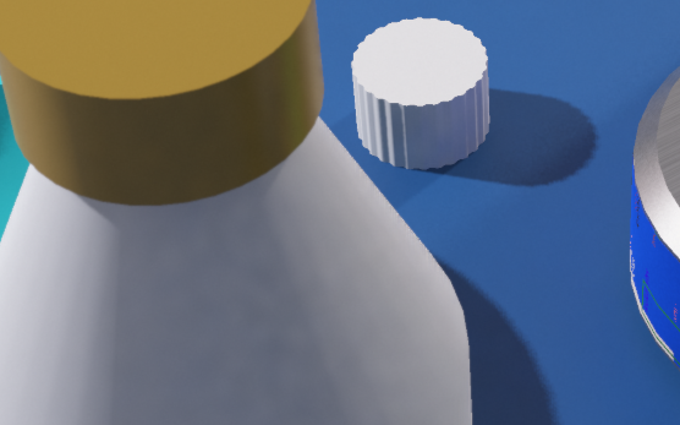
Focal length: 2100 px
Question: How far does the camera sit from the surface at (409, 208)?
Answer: roughly 409 mm

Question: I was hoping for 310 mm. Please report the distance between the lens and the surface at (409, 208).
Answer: roughly 409 mm

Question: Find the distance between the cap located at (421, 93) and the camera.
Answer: roughly 407 mm

